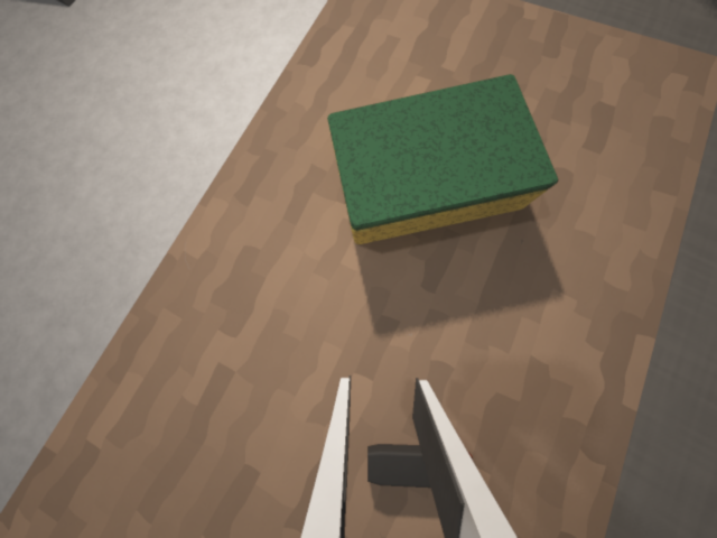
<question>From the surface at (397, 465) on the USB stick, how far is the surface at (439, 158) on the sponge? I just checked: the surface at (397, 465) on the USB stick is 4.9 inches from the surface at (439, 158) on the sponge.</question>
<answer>I get 4.9 inches.</answer>
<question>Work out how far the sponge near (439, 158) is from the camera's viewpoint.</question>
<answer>4.2 inches from the camera.</answer>
